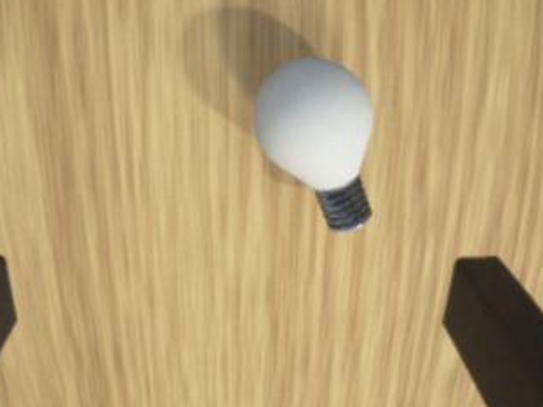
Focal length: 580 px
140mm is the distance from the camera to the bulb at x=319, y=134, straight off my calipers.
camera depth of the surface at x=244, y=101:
168mm.
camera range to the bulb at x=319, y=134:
140mm.
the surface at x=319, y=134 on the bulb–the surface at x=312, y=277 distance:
65mm.
